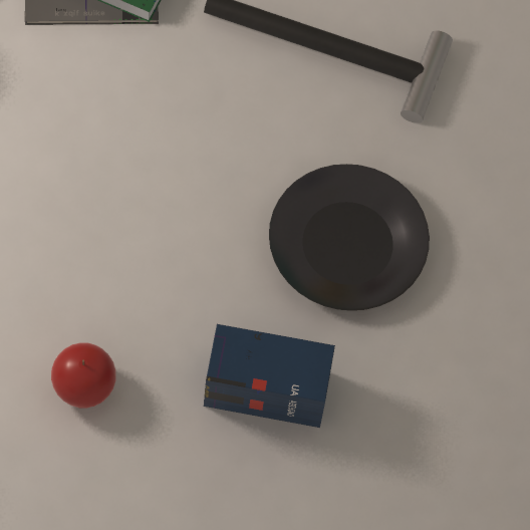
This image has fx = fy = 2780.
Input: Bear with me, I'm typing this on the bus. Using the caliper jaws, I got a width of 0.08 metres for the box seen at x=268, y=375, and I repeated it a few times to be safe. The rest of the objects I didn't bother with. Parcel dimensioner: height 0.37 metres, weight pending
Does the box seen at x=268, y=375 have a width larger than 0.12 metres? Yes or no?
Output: No.
